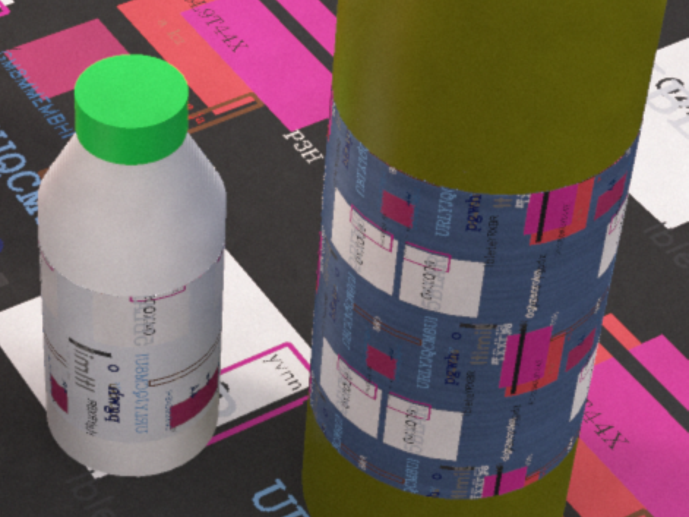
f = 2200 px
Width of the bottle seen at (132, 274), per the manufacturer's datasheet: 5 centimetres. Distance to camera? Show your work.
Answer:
Physical span ≈ 5.0 cm (given)
Endpoints: (40, 265), (223, 265)
Span in pixels = 223 - 40 = 183 px
Distance = focal length · physical span / span in pixels = 2200 · 5.0 / 183 = 60.1 cm
